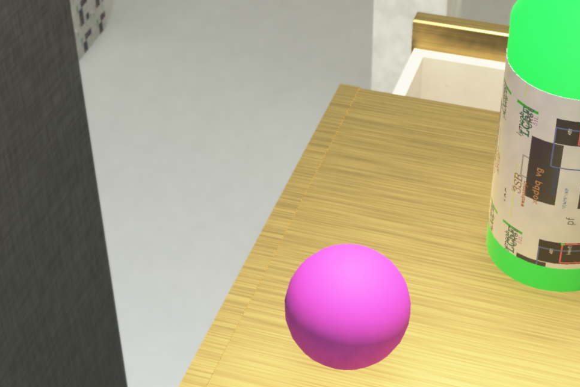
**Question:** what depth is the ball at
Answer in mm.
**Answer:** ~559 millimeters

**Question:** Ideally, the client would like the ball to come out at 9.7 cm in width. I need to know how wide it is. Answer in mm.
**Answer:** ~56 millimeters

